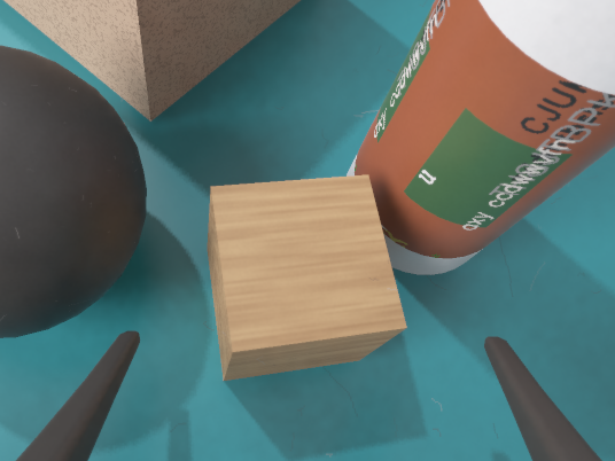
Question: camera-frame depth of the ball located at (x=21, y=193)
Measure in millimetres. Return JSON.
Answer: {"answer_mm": 99}

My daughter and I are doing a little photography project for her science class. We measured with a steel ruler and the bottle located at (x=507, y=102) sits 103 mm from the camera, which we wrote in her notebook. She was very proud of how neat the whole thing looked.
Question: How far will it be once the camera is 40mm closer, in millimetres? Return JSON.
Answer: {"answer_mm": 63}

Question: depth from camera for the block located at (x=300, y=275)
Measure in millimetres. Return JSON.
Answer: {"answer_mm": 125}

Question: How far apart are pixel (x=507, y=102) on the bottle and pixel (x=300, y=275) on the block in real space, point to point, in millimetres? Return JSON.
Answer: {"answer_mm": 56}

